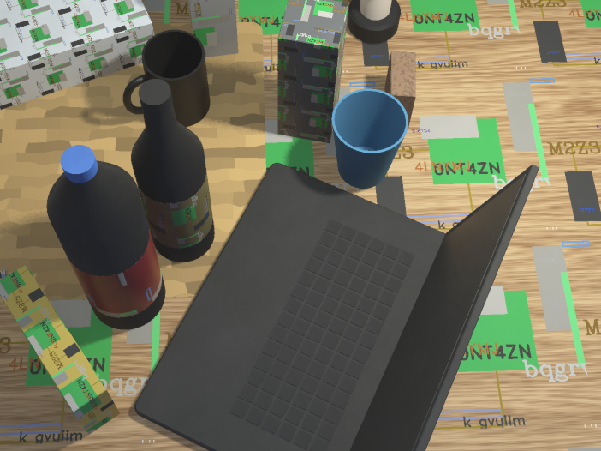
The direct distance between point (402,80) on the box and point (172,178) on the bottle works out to 0.354 m.
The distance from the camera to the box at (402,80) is 1.129 m.
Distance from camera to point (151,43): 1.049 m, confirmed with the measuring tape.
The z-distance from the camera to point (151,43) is 1.049 m.
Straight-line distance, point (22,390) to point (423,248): 0.458 m.
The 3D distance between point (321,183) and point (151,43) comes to 0.255 m.
